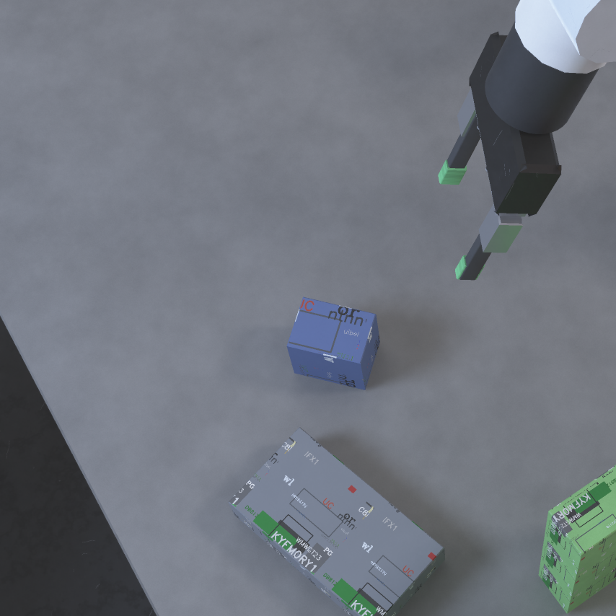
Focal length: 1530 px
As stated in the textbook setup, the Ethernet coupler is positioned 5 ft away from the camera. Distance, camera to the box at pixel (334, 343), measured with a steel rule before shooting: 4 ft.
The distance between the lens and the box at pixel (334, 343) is 4 ft.
